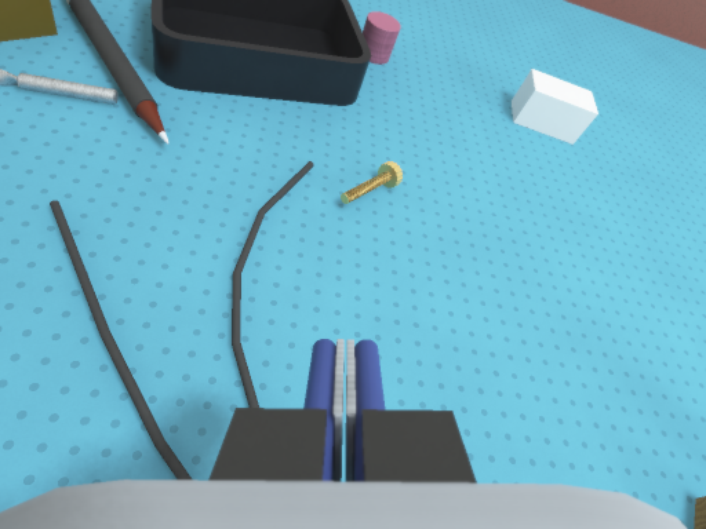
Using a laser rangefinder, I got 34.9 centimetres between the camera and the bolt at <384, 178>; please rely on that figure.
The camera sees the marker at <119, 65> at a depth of 33.5 centimetres.
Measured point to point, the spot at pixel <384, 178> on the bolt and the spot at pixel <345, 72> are 10.4 centimetres apart.
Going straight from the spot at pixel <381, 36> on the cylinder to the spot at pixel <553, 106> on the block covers 18.2 centimetres.
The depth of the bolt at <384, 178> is 34.9 centimetres.
